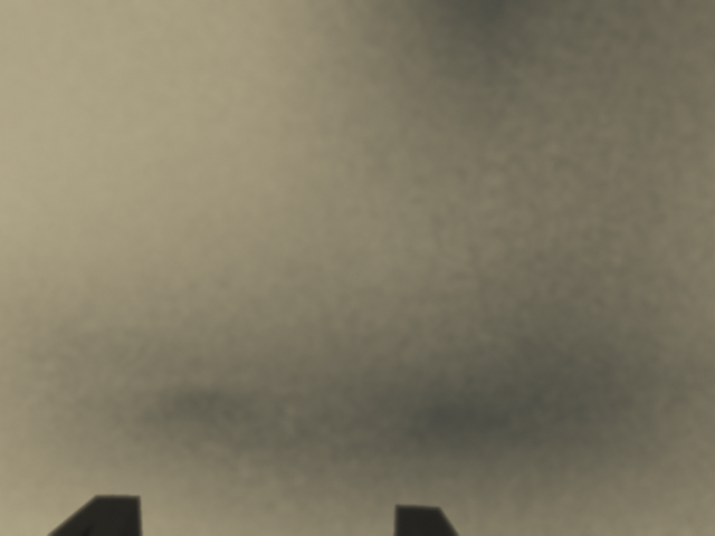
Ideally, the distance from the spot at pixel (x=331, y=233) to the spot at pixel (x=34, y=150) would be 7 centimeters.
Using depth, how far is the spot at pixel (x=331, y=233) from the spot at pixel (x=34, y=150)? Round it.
4 centimeters

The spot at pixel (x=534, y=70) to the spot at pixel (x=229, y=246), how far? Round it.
5 centimeters

